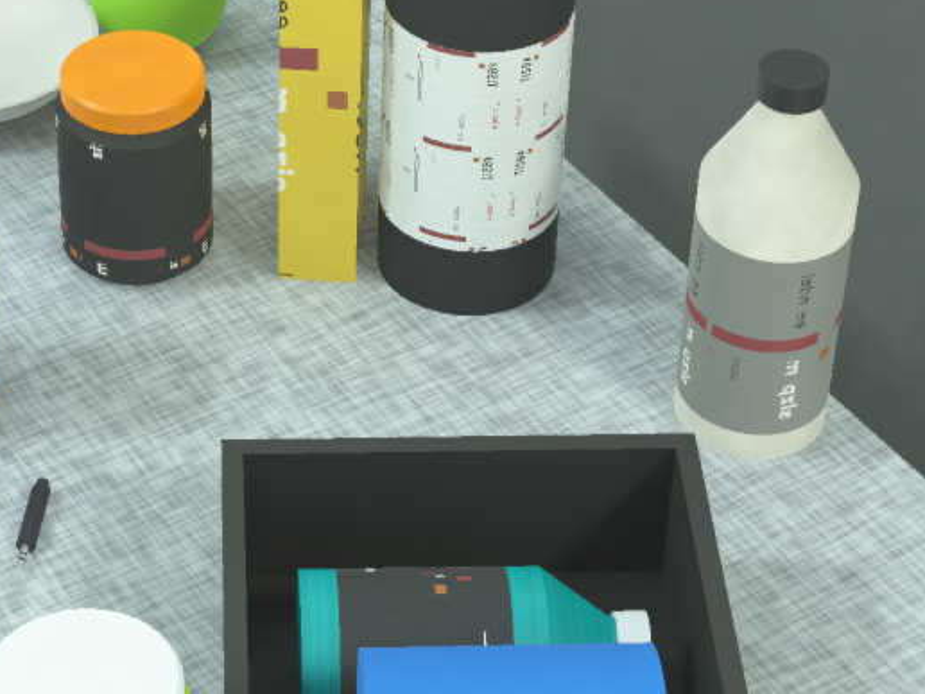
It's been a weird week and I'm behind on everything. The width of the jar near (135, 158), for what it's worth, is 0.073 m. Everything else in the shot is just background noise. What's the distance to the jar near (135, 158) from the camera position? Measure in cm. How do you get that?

Real size ≈ 7.3 cm (your figure)
Edge pixels: (58, 159), (211, 156)
Size in pixels = √((211 − 58)² + (159 − 156)²) = 153 px
Focal length ≈ 2930 px
Distance = focal length × real size ÷ size in pixels = 2930 × 7.3 ÷ 153 = 139.8 cm
